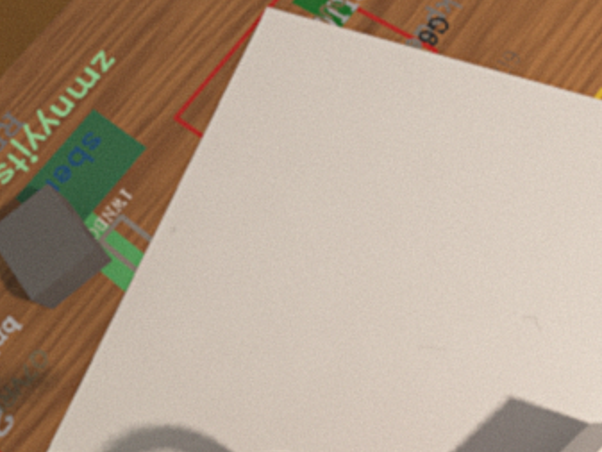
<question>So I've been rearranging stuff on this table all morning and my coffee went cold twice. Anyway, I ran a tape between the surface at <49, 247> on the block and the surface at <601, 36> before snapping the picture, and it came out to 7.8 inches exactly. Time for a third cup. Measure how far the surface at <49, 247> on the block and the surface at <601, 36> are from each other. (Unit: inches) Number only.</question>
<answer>7.8</answer>
